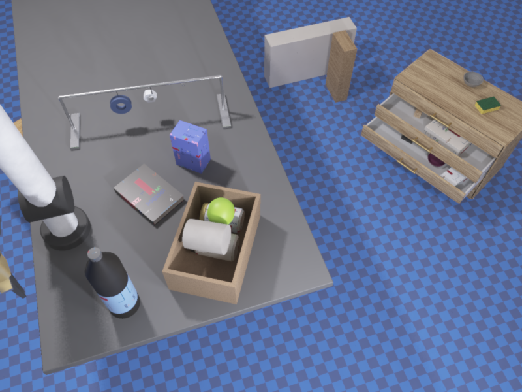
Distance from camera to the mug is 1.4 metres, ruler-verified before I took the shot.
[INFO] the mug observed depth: 1.4 metres
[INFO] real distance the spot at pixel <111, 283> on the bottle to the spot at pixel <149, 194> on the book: 0.45 metres
